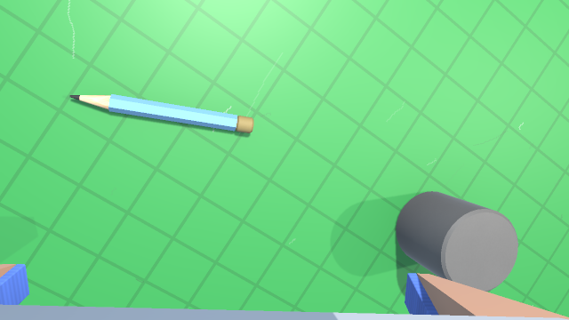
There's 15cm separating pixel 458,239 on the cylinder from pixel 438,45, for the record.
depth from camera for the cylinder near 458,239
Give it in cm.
28.3
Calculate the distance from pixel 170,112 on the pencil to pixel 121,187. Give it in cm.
6.2
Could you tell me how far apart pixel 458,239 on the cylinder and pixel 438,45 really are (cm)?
15
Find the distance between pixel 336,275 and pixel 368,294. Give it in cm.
3.3
